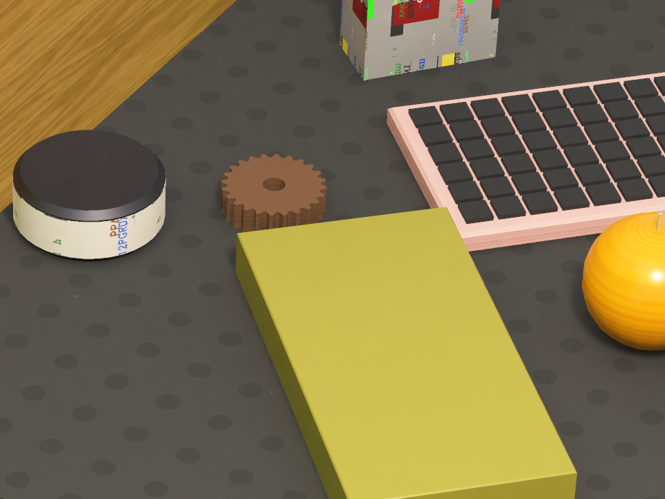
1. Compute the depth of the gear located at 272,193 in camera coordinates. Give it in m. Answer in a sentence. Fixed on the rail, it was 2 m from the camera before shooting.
I'll go with the given 2 m.
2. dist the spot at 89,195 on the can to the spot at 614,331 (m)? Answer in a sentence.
I get 0.3 m.
